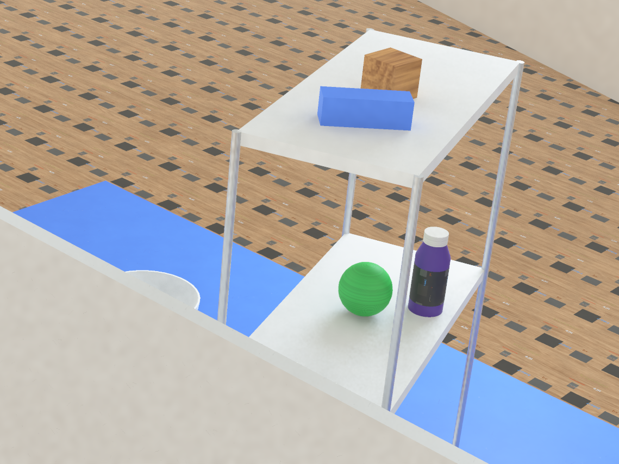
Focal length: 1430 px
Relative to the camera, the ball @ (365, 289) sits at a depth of 1.71 m.
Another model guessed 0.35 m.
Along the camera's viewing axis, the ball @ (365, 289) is 1.71 m out.
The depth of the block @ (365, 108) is 1.51 m.
